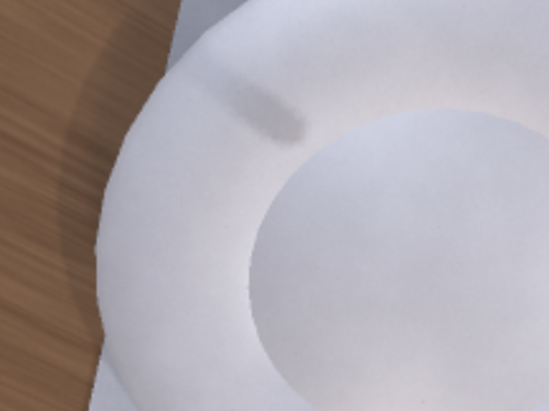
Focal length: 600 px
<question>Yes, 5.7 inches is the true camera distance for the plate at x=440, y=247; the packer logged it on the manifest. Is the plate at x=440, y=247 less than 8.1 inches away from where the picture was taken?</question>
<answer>Yes</answer>
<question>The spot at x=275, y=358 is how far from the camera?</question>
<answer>About 6.3 inches</answer>
